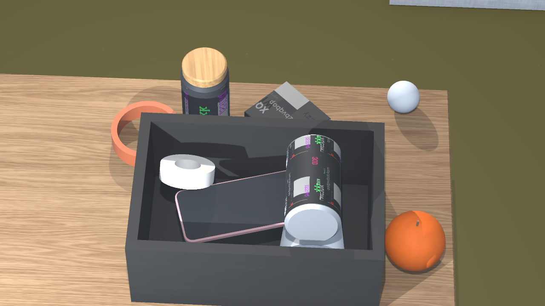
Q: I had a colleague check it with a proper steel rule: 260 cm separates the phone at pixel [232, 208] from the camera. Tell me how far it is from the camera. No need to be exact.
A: 260 cm
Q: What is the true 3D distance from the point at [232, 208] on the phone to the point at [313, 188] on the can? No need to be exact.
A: 17 cm
